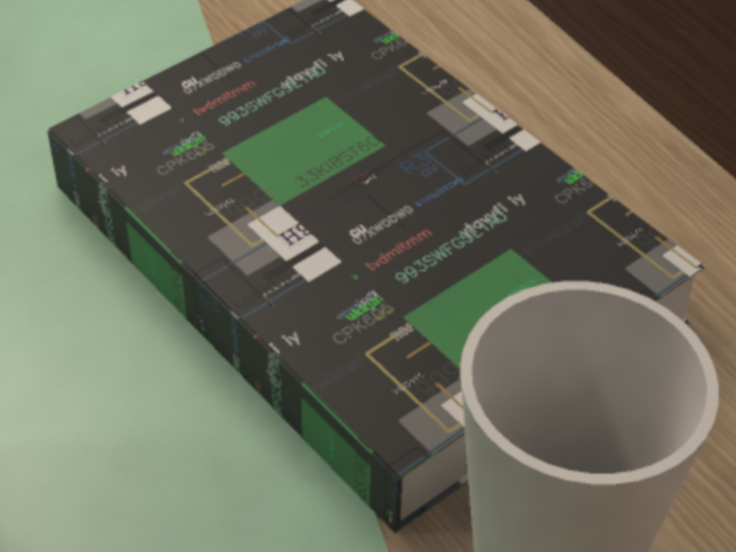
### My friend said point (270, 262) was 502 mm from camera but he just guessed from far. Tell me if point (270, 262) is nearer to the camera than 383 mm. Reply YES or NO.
NO

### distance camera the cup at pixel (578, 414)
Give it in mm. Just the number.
457

